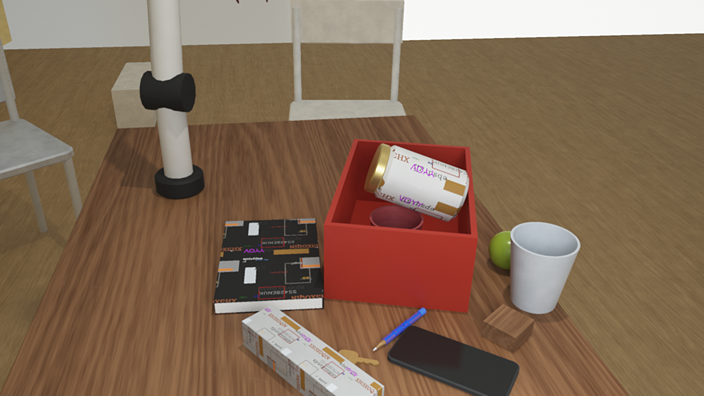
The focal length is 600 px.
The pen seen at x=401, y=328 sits 78 cm from the camera.
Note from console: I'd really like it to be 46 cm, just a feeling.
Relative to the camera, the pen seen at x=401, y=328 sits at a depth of 78 cm.
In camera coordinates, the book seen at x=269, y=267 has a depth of 88 cm.
